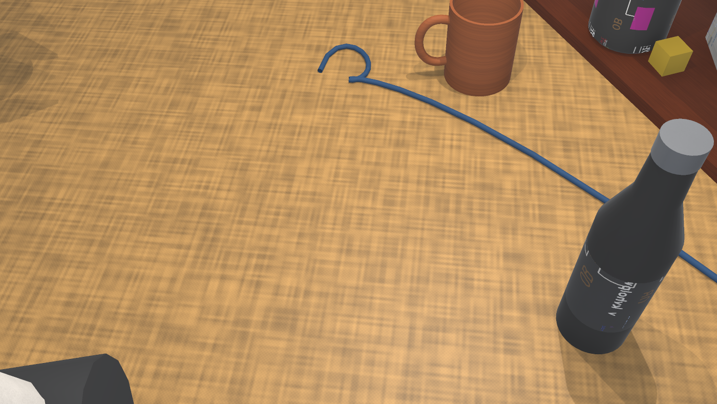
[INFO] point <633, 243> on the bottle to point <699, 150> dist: 8.2 cm
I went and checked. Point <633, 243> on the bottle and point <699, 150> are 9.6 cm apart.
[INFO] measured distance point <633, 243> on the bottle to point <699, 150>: 9.6 cm
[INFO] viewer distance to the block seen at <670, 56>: 83.1 cm
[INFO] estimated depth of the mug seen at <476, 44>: 80.7 cm
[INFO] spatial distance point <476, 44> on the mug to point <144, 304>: 50 cm
